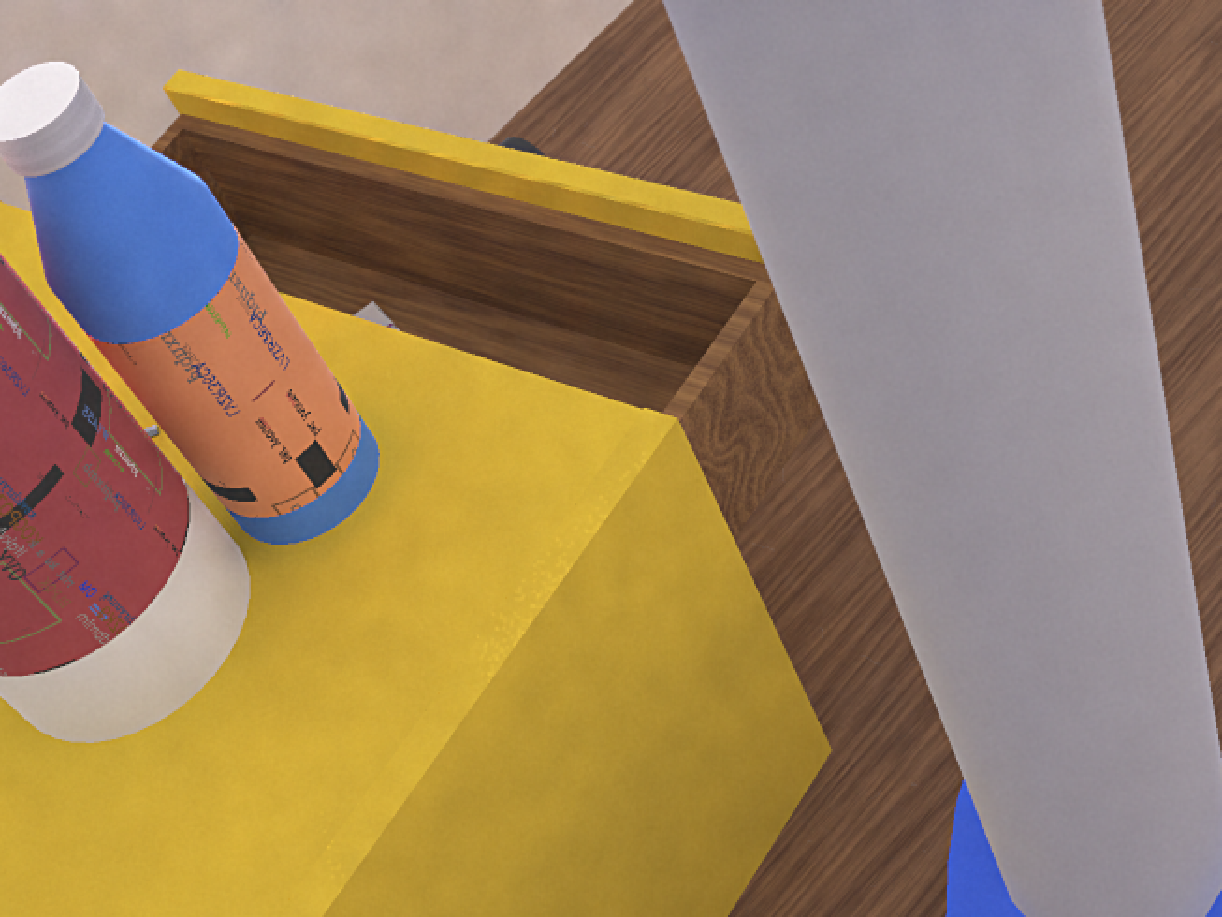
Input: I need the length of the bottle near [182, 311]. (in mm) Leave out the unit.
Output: 171
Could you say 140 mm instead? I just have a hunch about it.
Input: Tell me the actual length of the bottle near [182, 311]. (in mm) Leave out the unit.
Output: 171
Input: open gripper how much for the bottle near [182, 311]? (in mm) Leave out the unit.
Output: 52
